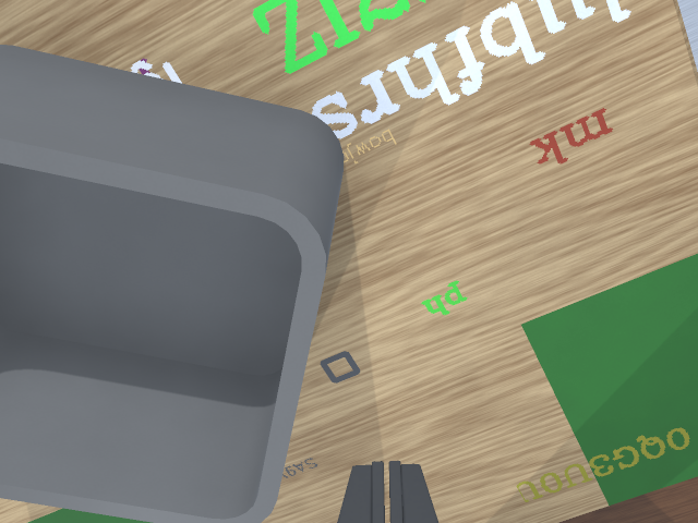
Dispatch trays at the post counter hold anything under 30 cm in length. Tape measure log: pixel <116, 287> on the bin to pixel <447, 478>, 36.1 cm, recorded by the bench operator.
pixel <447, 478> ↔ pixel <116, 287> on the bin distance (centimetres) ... 36.1
